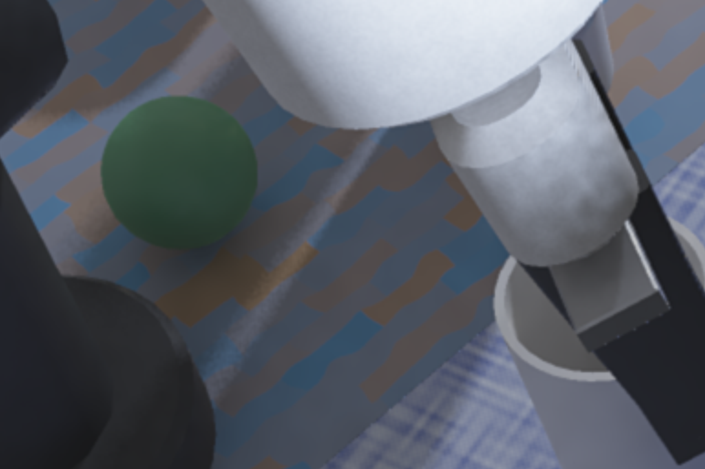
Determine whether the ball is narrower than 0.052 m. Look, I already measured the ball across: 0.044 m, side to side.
yep
